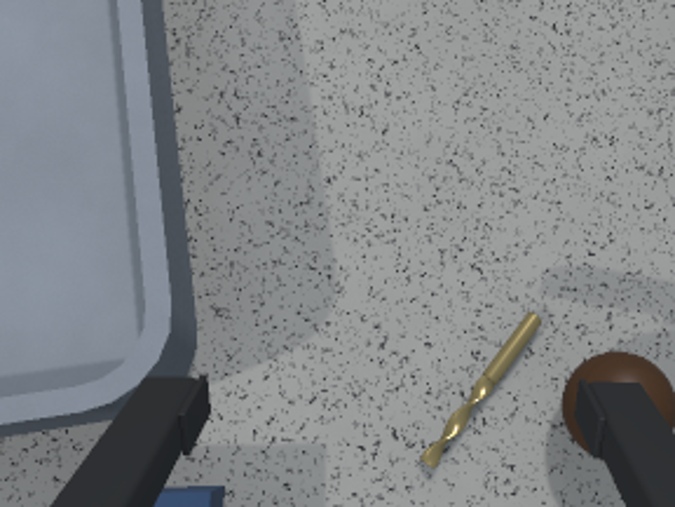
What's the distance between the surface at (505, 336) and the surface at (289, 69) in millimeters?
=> 140 mm
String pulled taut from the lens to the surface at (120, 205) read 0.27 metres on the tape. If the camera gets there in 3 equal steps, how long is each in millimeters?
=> 90 mm
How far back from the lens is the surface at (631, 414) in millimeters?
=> 127 mm
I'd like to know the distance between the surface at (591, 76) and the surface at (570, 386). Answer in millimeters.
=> 145 mm
